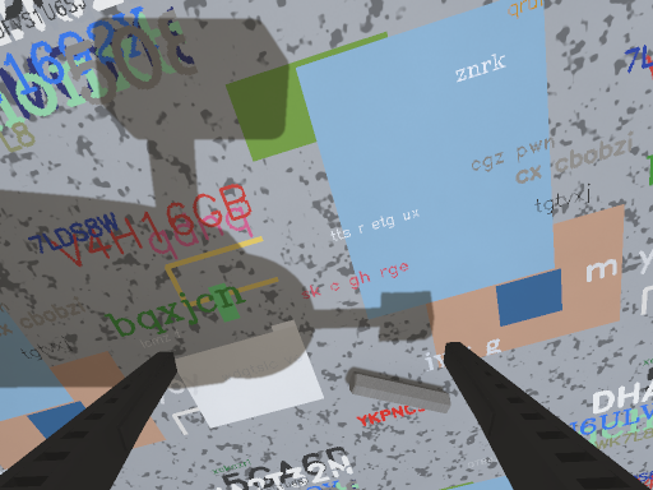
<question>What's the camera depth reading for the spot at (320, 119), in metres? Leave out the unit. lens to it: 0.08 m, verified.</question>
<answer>0.08</answer>
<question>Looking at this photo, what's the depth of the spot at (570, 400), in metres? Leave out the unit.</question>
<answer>0.12</answer>
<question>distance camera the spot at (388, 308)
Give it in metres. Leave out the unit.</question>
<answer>0.1</answer>
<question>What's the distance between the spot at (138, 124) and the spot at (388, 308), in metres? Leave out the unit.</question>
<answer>0.09</answer>
